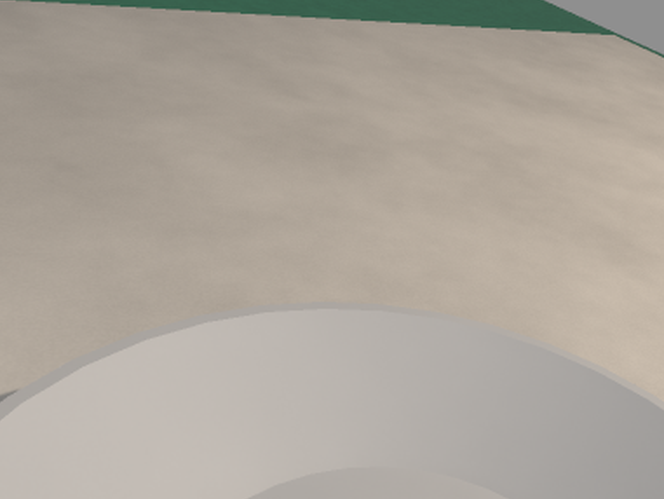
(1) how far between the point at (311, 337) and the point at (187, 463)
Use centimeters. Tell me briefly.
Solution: Straight line: 4 cm.
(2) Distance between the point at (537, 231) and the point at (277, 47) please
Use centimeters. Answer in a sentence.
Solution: The distance is about 20.7 cm.
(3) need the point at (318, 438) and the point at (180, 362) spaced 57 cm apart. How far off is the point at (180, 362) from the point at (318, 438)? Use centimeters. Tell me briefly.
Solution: About 3.3 cm apart.
